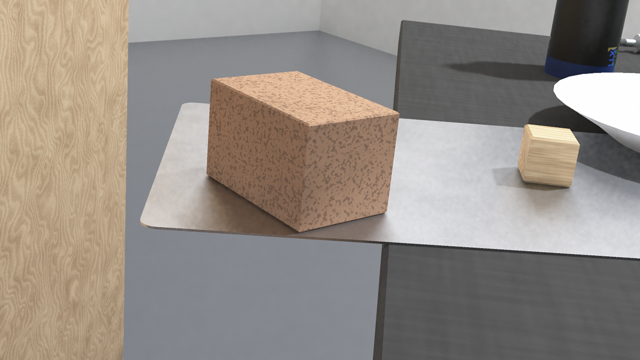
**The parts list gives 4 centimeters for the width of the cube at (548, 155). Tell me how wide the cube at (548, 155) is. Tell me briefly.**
4 centimeters wide.

